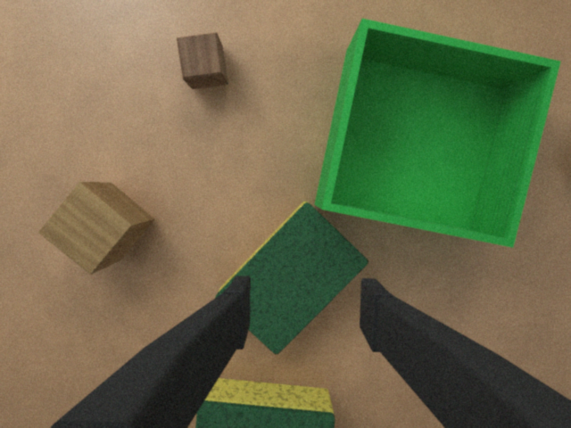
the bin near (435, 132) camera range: 292 mm.
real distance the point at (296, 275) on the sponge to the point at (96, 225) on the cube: 151 mm.
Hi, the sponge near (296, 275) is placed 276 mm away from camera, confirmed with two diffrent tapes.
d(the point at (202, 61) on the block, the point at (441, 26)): 194 mm.
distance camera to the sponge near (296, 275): 276 mm.
